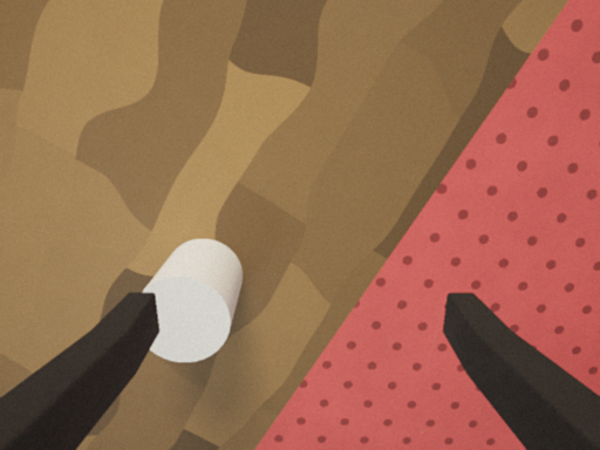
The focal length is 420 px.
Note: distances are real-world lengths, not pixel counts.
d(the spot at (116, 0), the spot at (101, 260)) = 16 cm
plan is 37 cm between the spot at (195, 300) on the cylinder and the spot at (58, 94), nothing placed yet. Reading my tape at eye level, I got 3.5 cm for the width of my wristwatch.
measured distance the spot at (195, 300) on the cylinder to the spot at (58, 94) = 15.1 cm
